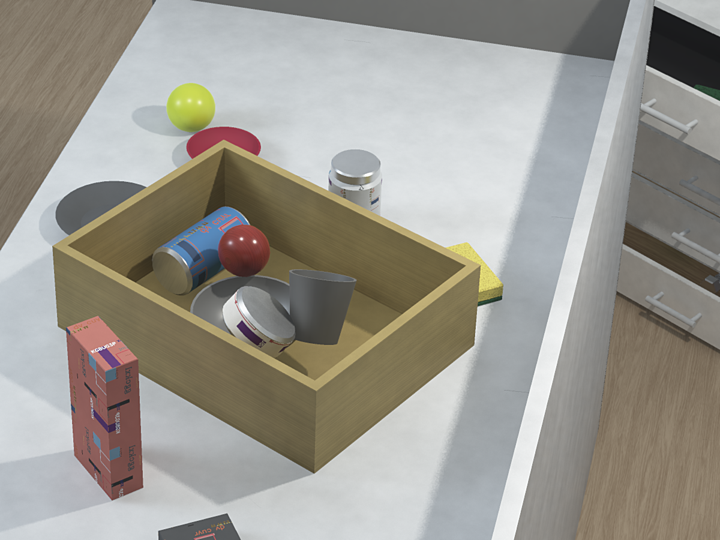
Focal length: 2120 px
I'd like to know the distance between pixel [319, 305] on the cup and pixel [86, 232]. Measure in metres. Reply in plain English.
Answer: A straight line from pixel [319, 305] on the cup to pixel [86, 232] would be 0.3 m long.
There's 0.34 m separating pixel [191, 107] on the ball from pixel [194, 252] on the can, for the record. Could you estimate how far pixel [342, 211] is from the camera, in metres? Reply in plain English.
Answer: Measured from the camera, pixel [342, 211] is 2.54 m away.
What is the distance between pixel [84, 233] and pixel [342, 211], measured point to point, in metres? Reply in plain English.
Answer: The Euclidean distance from pixel [84, 233] to pixel [342, 211] measures 0.31 m.
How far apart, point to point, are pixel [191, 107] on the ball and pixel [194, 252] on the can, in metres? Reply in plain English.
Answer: From pixel [191, 107] on the ball to pixel [194, 252] on the can it is 0.34 m.
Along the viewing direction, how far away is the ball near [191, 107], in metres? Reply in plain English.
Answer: Measured from the camera, the ball near [191, 107] is 2.82 m away.
